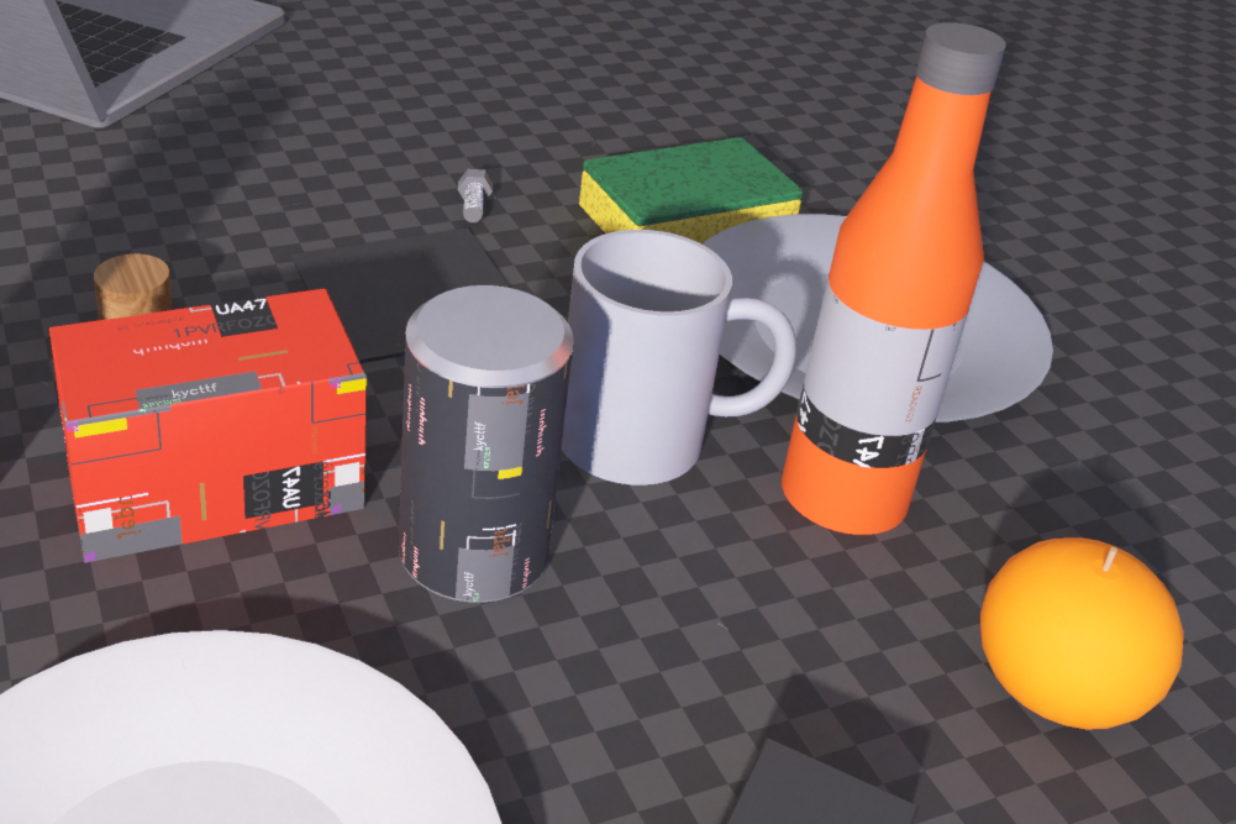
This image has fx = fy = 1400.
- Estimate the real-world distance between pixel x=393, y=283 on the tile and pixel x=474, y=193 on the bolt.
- Around 3.8 inches.
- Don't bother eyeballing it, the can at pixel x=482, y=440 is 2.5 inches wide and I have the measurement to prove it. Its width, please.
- 2.5 inches.
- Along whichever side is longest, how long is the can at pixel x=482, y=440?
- Around 5.3 inches.
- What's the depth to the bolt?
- Around 34.1 inches.
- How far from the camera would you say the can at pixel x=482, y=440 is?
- Around 21.5 inches.
